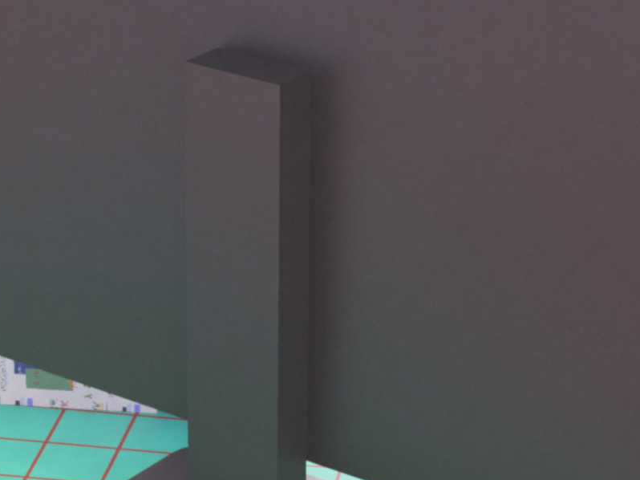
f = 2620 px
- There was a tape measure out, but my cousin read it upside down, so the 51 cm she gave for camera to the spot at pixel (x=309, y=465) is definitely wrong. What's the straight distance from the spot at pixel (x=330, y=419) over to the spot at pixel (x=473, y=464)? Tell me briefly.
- Roughly 8.3 cm.
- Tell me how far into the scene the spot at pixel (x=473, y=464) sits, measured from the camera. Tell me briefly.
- Approximately 124.1 cm.
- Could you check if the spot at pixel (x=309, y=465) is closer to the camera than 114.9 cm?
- No
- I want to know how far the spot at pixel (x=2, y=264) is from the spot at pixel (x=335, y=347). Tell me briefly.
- approx 21.4 cm
